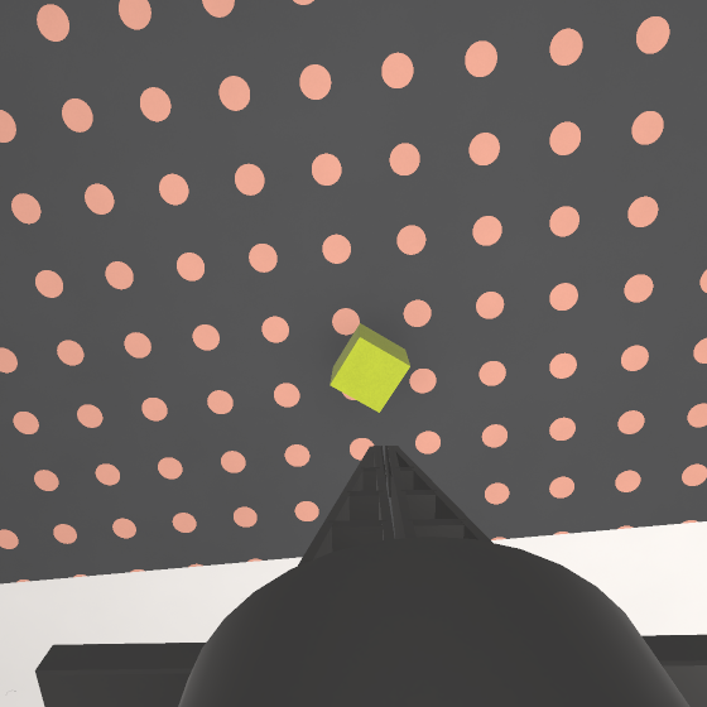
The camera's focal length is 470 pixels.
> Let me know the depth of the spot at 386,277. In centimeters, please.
21 cm.
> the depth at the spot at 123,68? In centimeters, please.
18.7 cm.
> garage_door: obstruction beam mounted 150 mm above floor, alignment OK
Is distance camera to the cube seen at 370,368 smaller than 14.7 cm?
No.
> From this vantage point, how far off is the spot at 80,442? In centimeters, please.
23.6 cm.
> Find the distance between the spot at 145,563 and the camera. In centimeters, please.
25.7 cm.
